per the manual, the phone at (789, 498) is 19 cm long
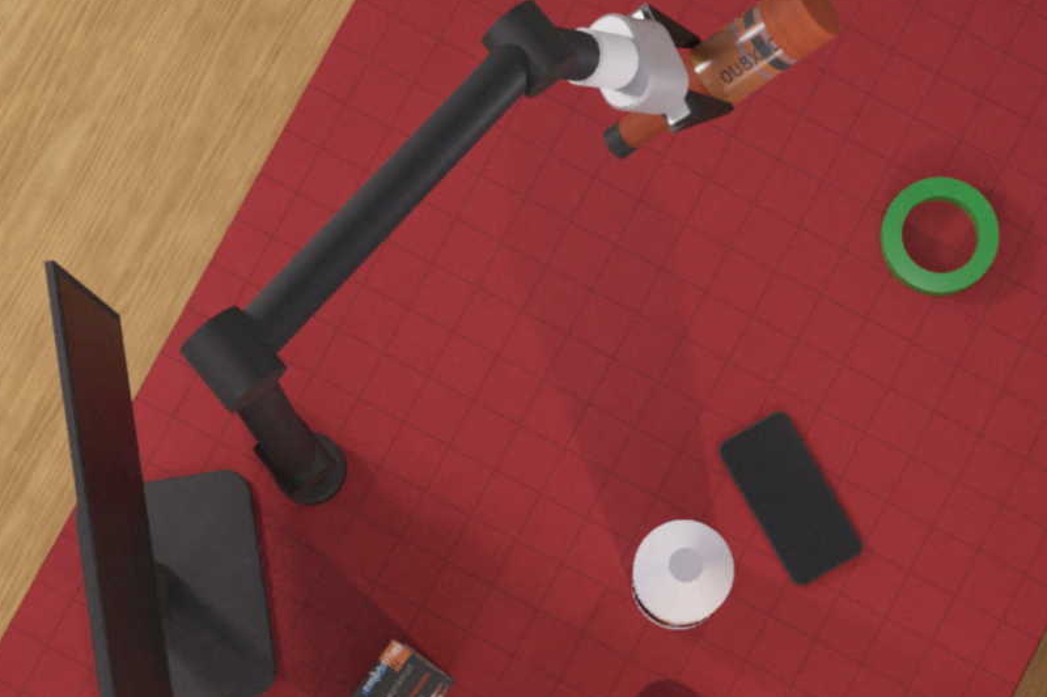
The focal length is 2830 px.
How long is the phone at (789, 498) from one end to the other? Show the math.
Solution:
True size ≈ 19.0 cm (from the question)
So the length is 19.0 cm.
